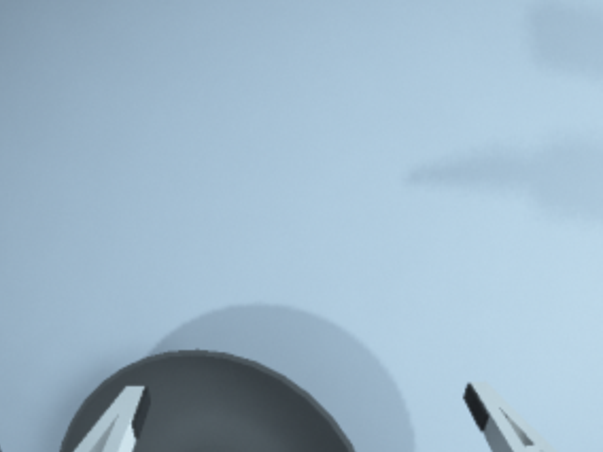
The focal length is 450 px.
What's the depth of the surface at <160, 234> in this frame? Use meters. 0.309
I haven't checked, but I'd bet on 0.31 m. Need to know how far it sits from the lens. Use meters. 0.309
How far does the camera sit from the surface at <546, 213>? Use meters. 0.269
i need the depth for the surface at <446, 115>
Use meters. 0.305
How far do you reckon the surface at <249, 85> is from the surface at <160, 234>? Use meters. 0.134
